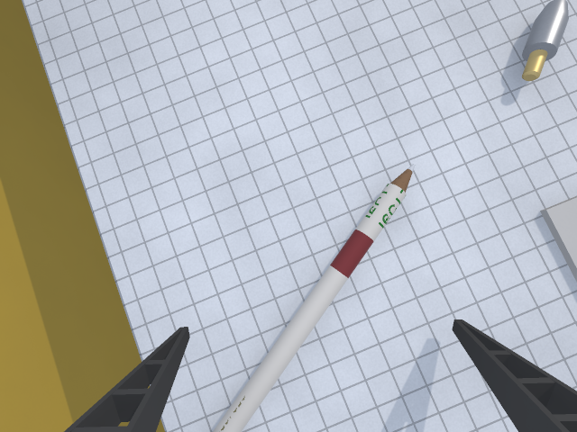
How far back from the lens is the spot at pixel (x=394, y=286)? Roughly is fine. Estimated at 4 in.
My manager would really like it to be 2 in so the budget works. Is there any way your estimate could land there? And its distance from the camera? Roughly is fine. The camera is 4 in from the spot at pixel (x=394, y=286).
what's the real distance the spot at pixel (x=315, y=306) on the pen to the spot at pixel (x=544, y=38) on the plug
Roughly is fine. Approximately 5 in.
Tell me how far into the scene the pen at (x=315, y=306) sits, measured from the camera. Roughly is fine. Depth: 4 in.
